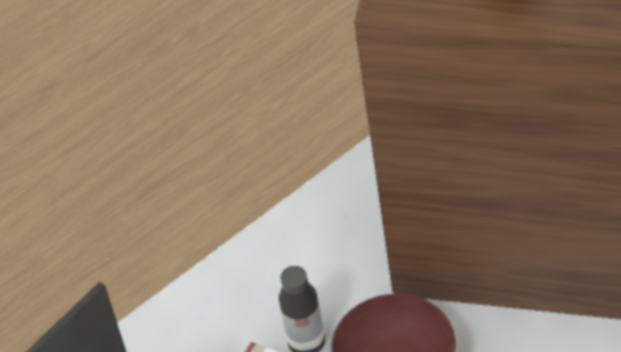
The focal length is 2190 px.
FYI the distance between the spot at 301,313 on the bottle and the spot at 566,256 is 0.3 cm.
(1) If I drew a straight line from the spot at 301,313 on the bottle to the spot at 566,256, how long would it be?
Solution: About 0.3 m, going by the photo. Is 0.3 cm a typo?
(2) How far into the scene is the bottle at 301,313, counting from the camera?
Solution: 2.5 m
